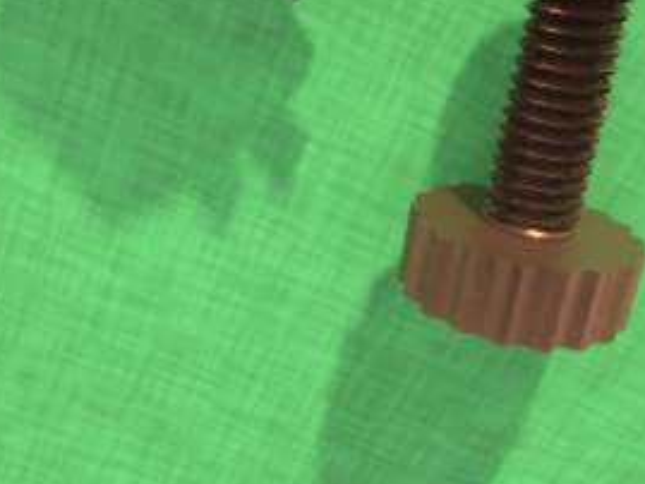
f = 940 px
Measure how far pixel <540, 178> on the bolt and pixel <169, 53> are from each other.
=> Close to 0.066 m.
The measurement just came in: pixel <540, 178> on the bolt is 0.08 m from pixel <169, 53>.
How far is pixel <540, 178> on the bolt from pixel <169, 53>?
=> The answer is 0.08 m.
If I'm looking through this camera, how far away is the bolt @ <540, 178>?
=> It's 0.168 m away.
